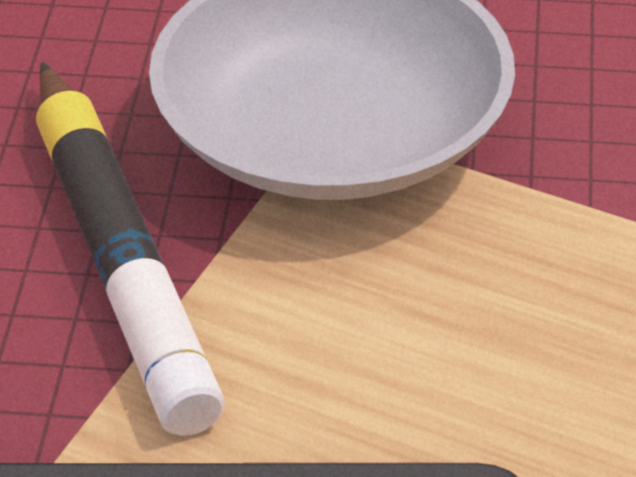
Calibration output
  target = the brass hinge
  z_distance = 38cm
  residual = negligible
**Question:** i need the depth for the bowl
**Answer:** 49.1cm

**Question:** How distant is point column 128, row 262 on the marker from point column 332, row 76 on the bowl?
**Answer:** 8.4cm

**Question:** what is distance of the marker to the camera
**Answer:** 43cm

